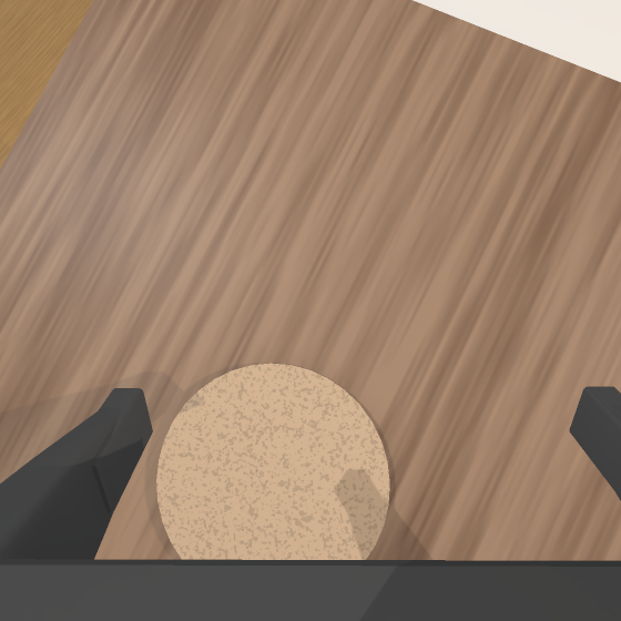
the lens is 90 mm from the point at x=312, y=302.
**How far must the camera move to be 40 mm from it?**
That would be 50 mm.

